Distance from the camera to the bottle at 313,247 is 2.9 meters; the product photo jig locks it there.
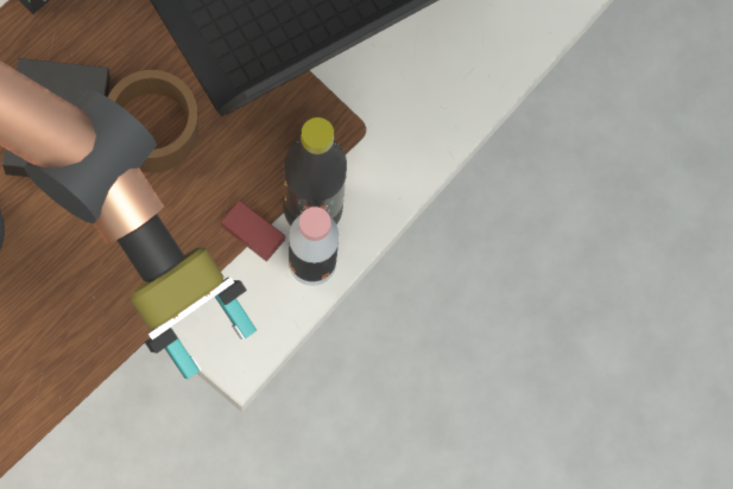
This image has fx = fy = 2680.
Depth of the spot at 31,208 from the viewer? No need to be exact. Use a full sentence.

Relative to the camera, the spot at 31,208 sits at a depth of 3 meters.

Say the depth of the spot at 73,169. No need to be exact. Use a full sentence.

Measured from the camera, the spot at 73,169 is 2.5 meters away.

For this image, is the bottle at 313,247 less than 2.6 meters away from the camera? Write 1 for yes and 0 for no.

0

